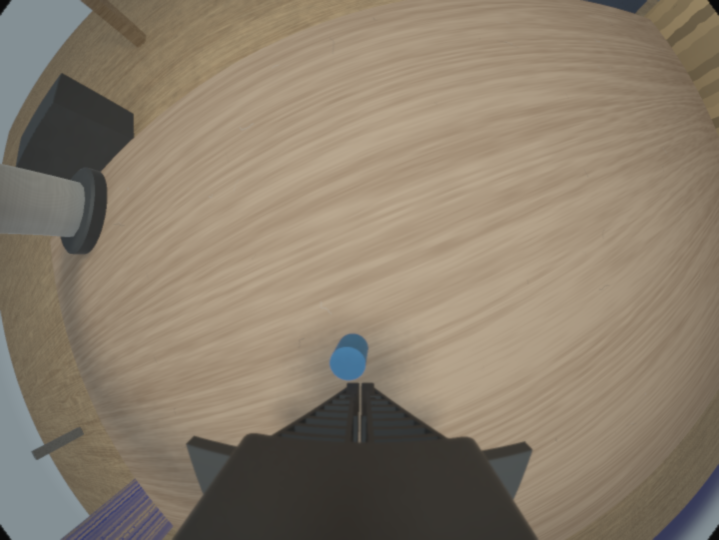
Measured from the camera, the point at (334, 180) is 161 mm away.
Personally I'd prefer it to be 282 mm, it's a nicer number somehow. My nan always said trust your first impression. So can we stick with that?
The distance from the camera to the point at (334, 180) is 161 mm.
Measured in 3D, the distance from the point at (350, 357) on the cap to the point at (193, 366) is 130 mm.
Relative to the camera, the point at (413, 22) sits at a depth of 154 mm.
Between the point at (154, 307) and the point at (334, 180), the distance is 171 mm.
